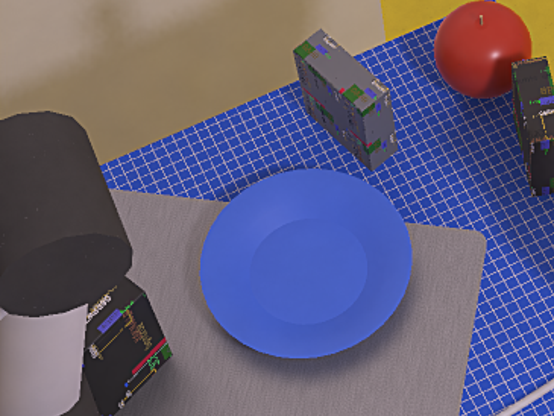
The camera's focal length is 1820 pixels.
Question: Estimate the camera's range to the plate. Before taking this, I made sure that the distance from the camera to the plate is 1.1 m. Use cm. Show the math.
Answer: Depth = 110.0 cm (as stated)
Answer: 110.0 cm
